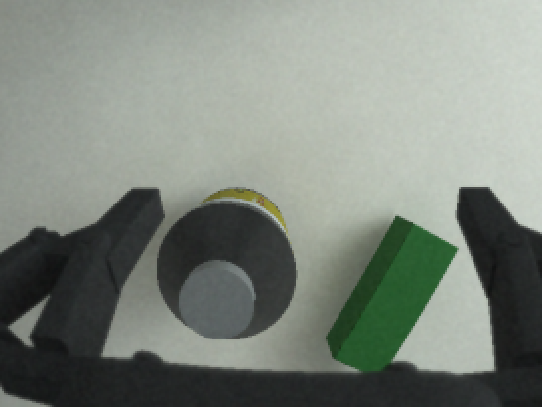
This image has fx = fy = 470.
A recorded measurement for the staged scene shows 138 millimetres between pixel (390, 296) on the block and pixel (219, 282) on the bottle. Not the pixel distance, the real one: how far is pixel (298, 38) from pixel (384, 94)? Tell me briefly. 65 millimetres
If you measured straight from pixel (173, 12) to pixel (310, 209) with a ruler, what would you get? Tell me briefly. Straight line: 154 millimetres.
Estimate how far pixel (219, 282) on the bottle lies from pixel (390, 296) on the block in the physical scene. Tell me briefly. According to the information above, 138 millimetres.
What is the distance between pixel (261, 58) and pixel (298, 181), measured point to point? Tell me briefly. Straight line: 81 millimetres.
